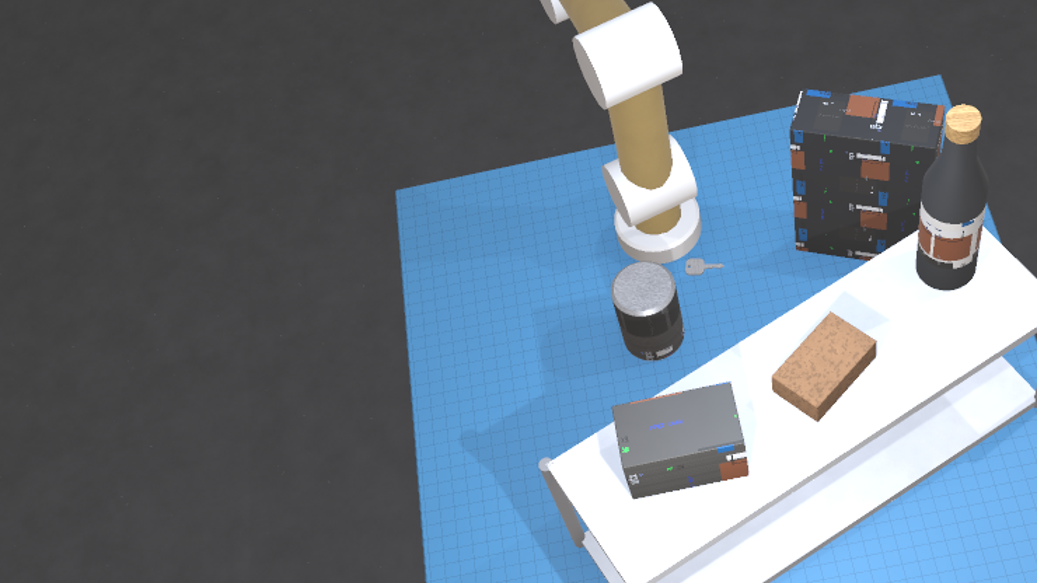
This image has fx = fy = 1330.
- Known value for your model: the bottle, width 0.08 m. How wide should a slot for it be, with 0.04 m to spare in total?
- 0.12 m.
